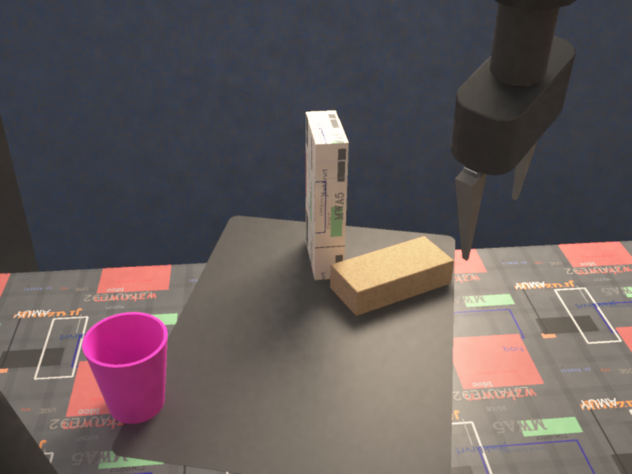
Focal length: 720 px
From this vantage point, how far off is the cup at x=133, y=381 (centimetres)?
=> 63.7 cm, roughly.
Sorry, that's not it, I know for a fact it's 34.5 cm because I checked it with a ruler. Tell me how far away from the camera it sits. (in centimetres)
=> That's 34.5 cm.
